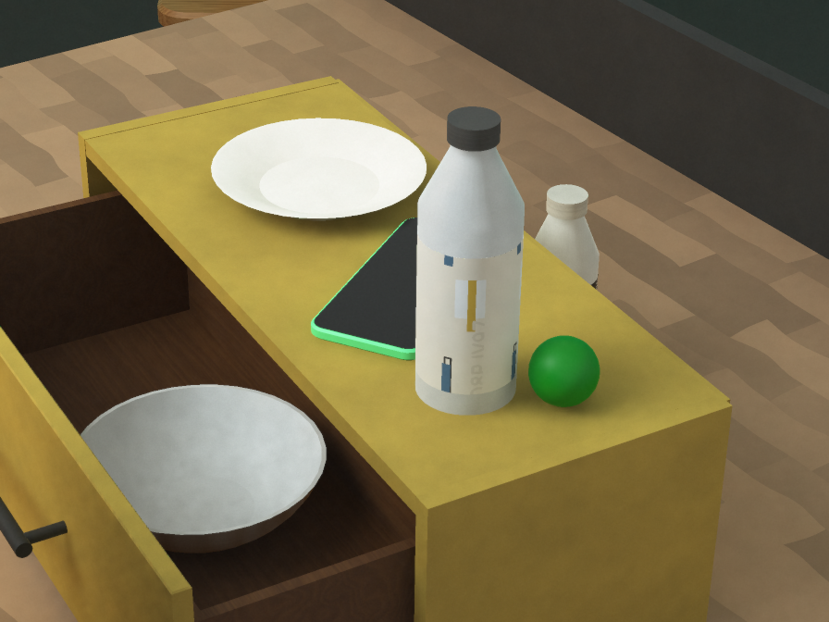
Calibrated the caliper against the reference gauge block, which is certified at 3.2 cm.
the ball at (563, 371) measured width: 4.1 cm.
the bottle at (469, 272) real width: 6 cm.
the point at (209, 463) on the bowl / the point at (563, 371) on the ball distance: 33.4 cm.
